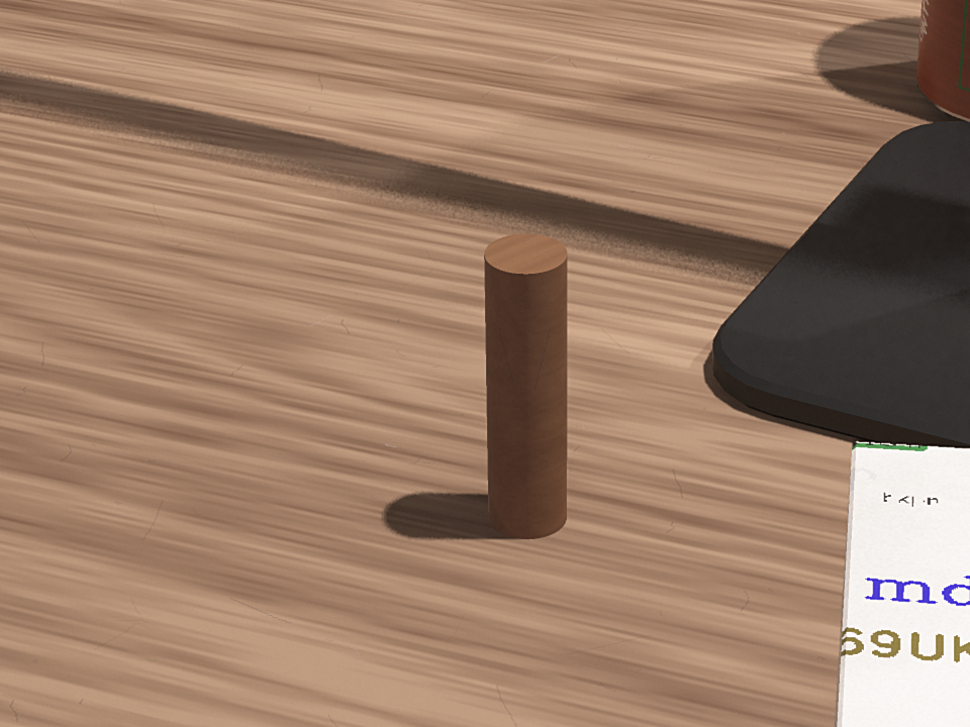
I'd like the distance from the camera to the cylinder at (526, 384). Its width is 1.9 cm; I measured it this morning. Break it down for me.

Real size ≈ 1.9 cm (given)
Endpoints: (486, 386), (566, 386)
Apparent size = 566 − 486 = 80 px
Focal length ≈ 2810 px
Depth = focal length × real size ÷ apparent size = 2810 × 1.9 ÷ 80 = 66.7 cm
